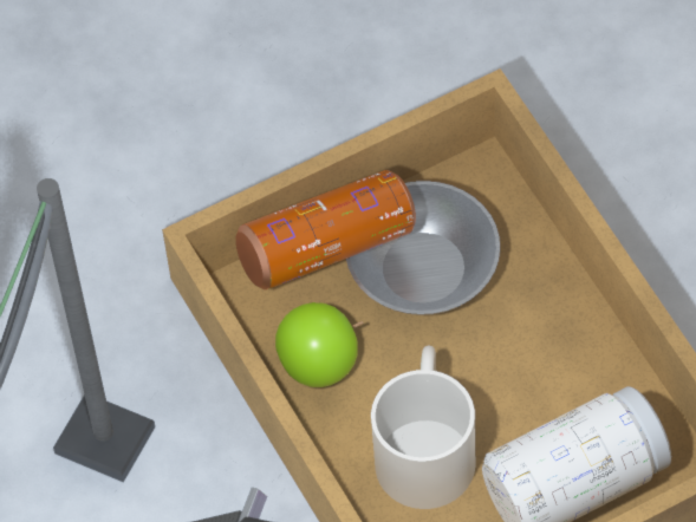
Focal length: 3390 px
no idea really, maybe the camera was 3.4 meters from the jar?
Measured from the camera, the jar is 2.5 meters away.
